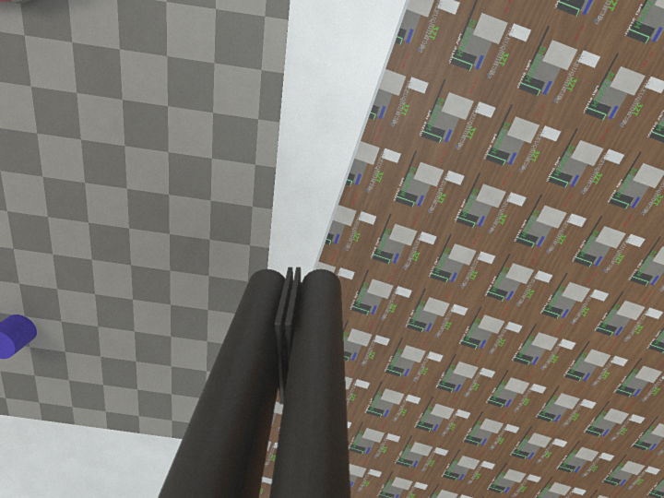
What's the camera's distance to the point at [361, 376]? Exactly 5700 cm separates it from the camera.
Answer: It looks closer to 123.1 cm, so I'd double-check that 5700 cm.
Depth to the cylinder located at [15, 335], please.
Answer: 29.2 cm
